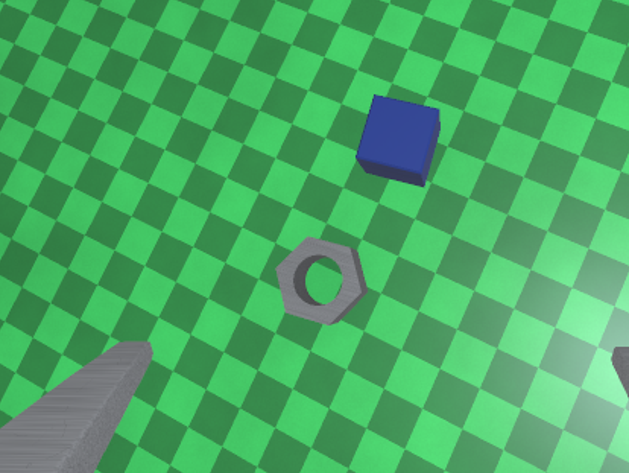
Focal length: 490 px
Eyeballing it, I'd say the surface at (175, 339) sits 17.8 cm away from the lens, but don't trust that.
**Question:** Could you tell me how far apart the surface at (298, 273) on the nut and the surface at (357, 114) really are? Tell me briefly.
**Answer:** Somewhere around 7.6 cm.

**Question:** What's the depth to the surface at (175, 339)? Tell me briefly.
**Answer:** Looks like 23.3 cm.

